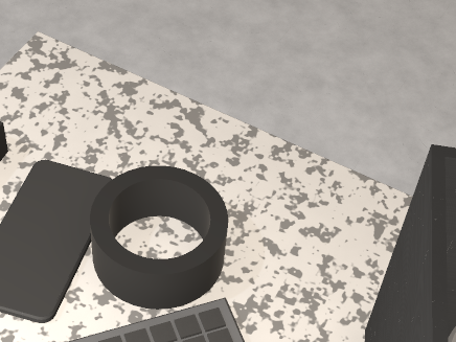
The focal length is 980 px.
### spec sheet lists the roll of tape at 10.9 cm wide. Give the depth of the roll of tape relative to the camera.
86 cm.

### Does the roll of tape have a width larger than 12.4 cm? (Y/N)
N.

